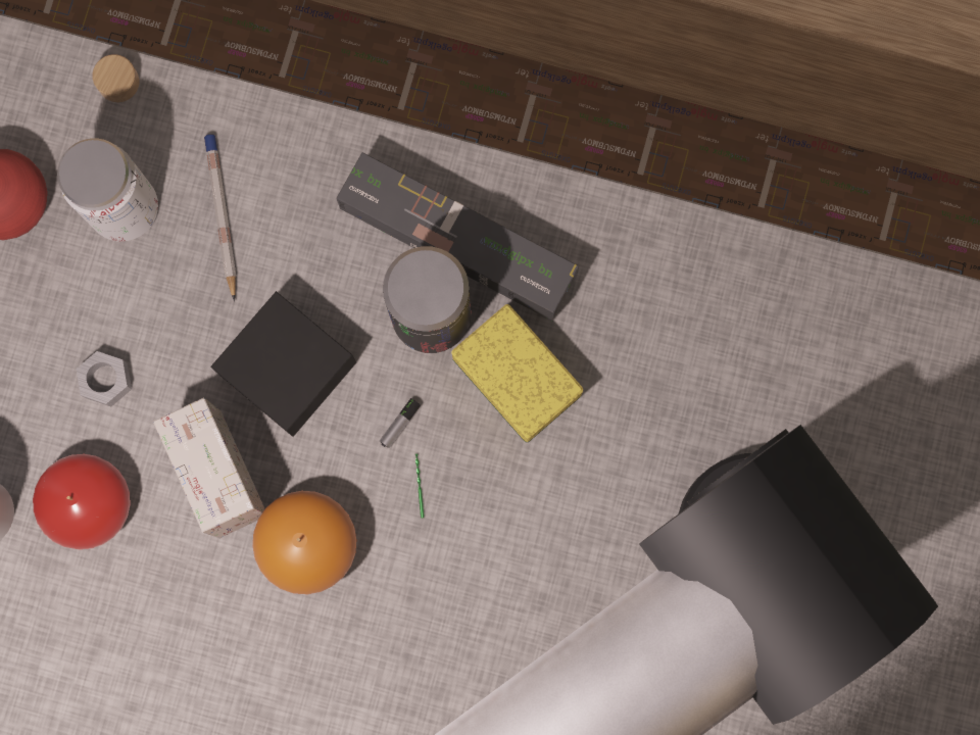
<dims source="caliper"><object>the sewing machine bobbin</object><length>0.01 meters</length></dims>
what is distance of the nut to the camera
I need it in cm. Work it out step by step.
Real span ≈ 4.7 cm
Edge pixels: (76, 369), (131, 388)
Span in pixels = √((131 − 76)² + (388 − 369)²) = 58 px
Focal length ≈ 1840 px
Distance = focal length × real span / span in pixels = 1840 × 4.7 / 58 = 149.1 cm
